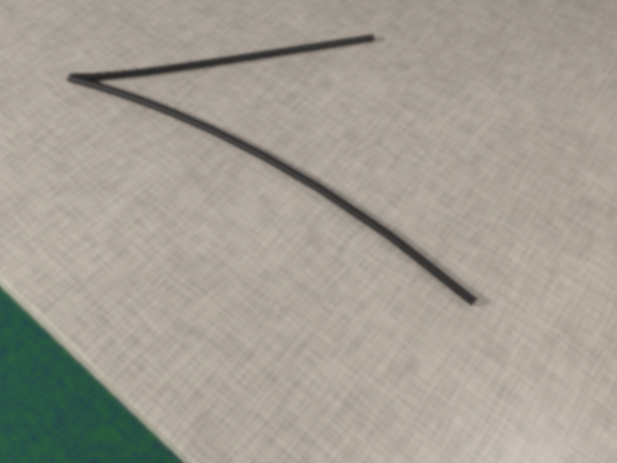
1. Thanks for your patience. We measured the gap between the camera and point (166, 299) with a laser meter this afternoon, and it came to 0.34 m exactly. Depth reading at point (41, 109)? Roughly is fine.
around 0.4 m
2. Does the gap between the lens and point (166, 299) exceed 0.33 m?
yes
